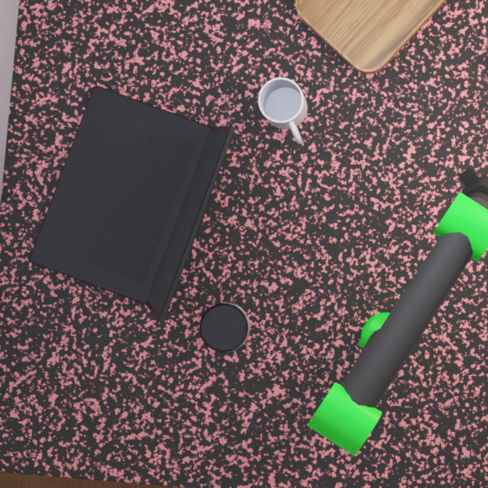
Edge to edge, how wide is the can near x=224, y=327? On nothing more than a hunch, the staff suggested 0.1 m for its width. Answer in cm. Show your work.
Depth ~ 210.8 cm
Edge pixels: (199, 327), (249, 327)
Span in pixels = 249 - 199 = 50 px
Focal length ~ 1220 px
Actual span = depth * span in pixels / focal length = 210.8 * 50 / 1220 = 8.6 cm
